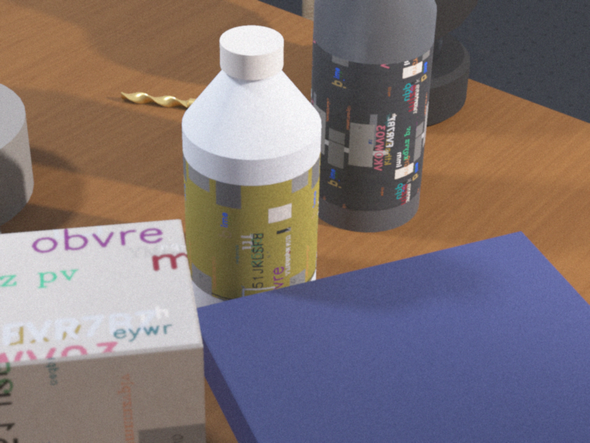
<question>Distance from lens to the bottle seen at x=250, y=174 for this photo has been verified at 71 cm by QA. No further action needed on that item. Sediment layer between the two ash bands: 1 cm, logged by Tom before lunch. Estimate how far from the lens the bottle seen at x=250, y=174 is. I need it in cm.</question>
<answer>71 cm</answer>
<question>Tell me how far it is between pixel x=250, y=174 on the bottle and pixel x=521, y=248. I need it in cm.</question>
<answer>18.9 cm</answer>
